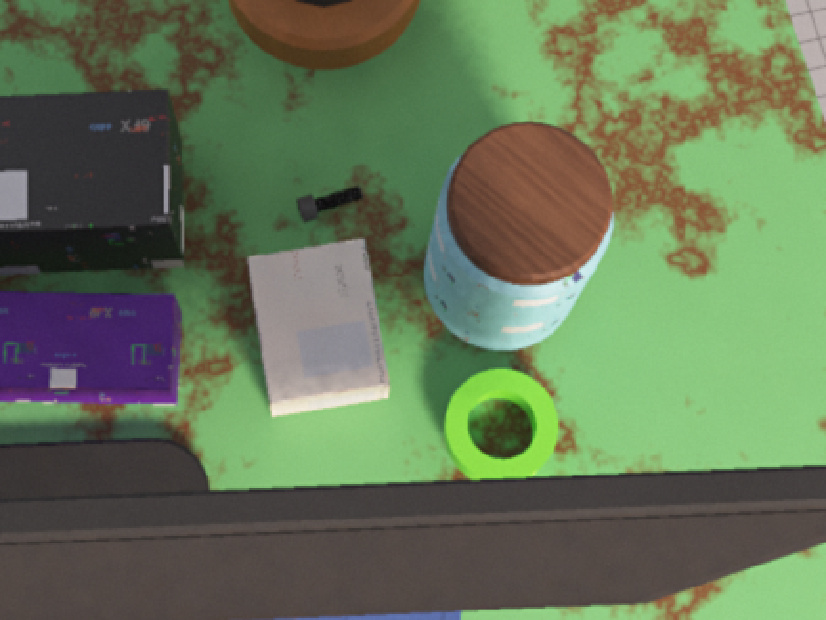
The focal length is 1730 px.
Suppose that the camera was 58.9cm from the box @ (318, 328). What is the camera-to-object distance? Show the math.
Distance = 58.9 cm (your figure)
There's nothing to calculate: the depth is 58.9 cm.
